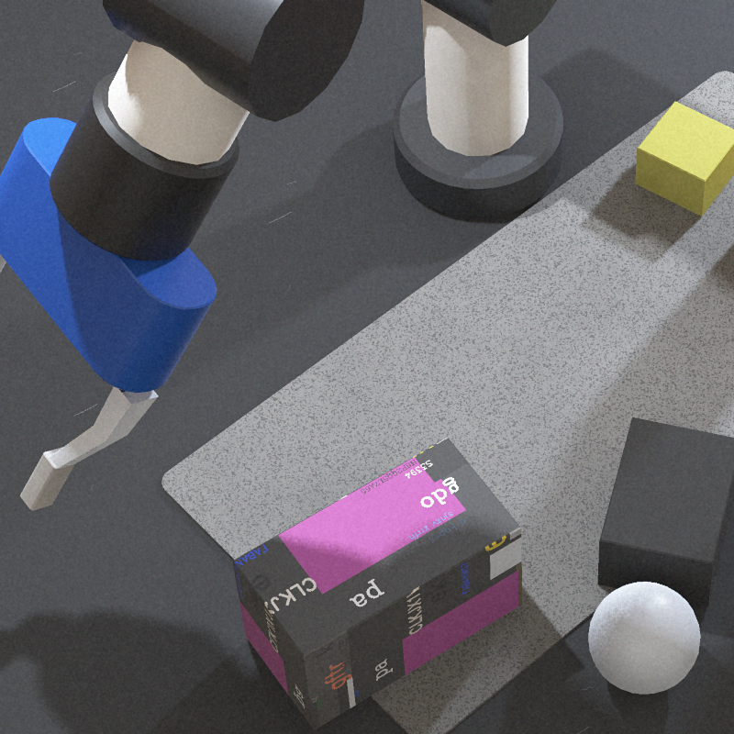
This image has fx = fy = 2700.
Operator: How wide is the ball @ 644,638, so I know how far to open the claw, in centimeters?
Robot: 6 cm
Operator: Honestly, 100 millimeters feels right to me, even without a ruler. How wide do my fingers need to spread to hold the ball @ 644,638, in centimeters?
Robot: 6 cm
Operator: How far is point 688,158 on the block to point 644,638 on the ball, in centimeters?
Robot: 32 cm
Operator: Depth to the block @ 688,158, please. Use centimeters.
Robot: 154 cm
